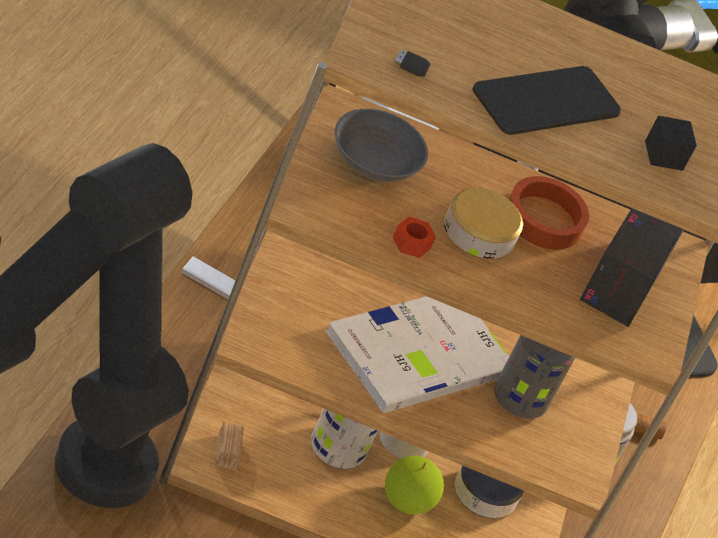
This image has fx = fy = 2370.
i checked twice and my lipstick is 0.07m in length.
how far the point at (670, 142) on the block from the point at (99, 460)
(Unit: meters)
0.82m
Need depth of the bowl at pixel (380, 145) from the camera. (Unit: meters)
2.73m
